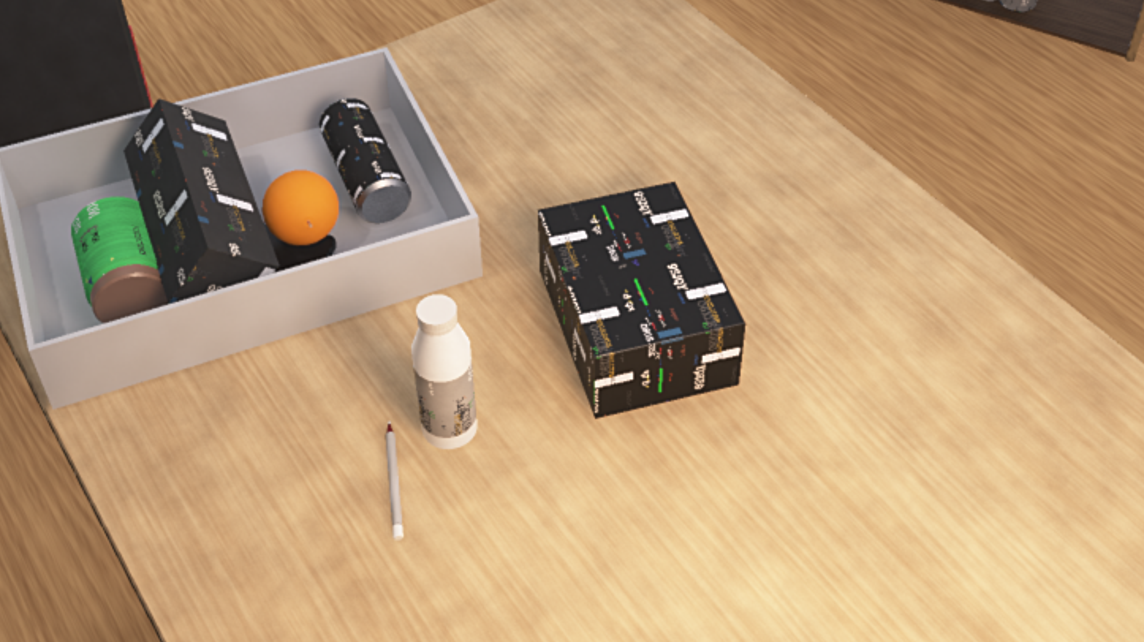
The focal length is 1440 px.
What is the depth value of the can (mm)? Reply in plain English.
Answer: The distance from the camera to the can is 1327mm.
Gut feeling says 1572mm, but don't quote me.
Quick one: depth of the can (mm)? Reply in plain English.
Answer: The scene depth at the can is 1327mm.
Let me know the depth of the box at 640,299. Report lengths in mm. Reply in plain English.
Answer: In camera coordinates, the box at 640,299 has a depth of 1164mm.
